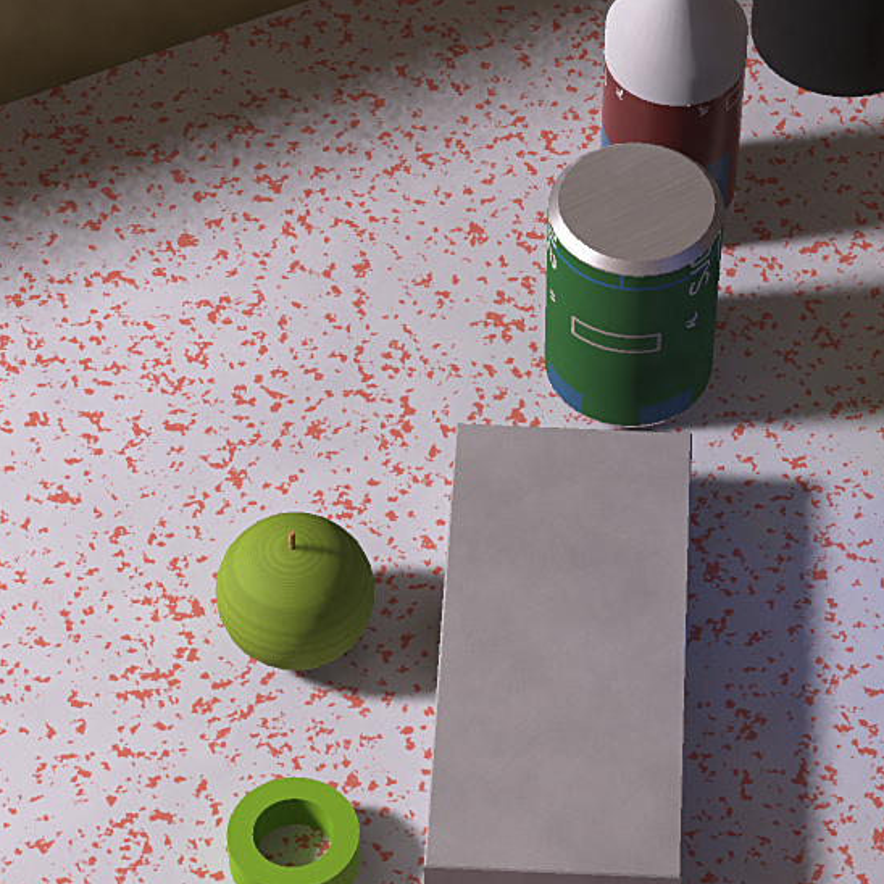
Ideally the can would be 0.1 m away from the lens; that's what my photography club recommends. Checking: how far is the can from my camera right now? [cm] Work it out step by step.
Real span ≈ 7.2 cm
Edge pixels: (548, 279), (717, 291)
Span in the image = √((717 - 548)² + (291 - 279)²) = 169 px
Focal length ≈ 3840 px
Depth = focal length · real span / span in the image = 3840 · 7.2 / 169 = 163.6 cm
